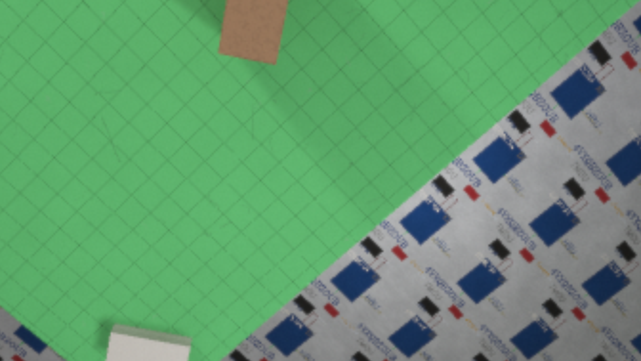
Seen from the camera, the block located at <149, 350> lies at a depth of 47.7 centimetres.
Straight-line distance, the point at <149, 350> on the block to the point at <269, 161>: 16.2 centimetres.
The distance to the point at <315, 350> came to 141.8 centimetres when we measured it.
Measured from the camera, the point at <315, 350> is 141.8 centimetres away.
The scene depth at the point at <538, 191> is 136.4 centimetres.
